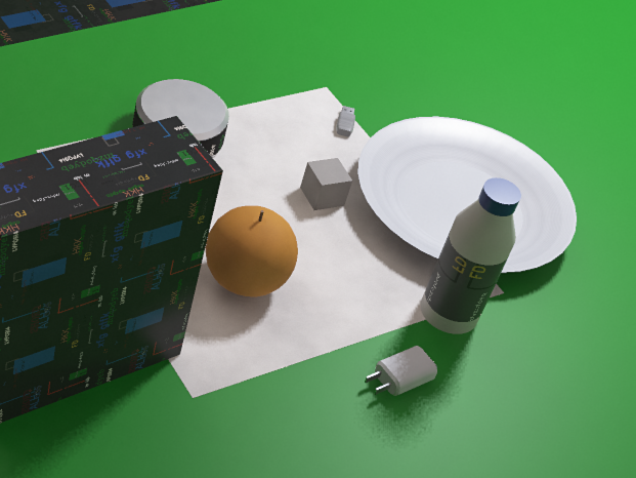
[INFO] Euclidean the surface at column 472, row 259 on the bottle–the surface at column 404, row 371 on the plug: 4.1 inches
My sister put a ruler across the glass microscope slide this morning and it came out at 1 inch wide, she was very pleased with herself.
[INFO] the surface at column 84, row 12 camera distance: 106.9 inches
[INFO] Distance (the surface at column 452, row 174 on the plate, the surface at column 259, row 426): 14.5 inches
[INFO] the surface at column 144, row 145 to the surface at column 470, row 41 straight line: 24.6 inches
